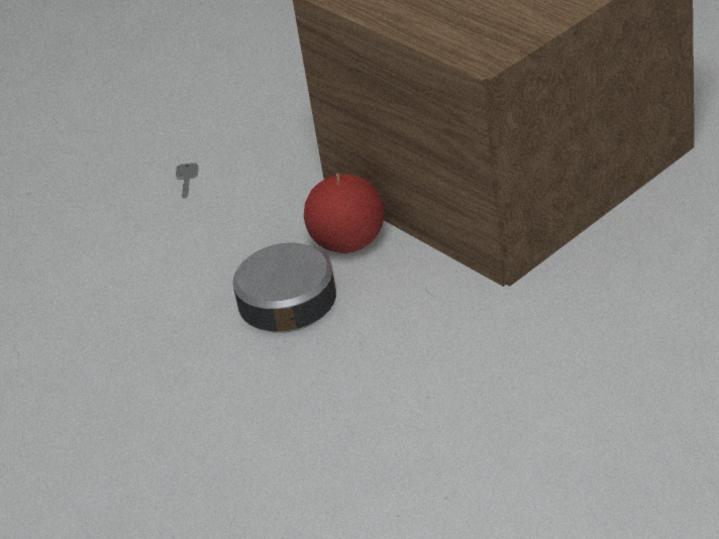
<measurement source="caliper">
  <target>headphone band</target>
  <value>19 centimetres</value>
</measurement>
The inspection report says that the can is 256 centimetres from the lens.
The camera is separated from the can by 256 centimetres.
